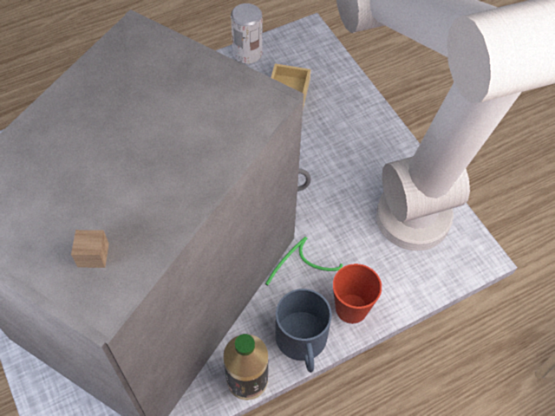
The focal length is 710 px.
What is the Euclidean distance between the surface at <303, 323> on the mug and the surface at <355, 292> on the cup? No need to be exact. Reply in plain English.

roughly 11 cm

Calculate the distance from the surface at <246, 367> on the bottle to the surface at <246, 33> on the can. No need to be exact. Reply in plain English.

It comes to 74 cm.

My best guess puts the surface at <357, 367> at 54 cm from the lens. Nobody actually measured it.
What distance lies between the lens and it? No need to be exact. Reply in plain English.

Somewhere near 216 cm.

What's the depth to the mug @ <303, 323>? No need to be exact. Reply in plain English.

125 cm.

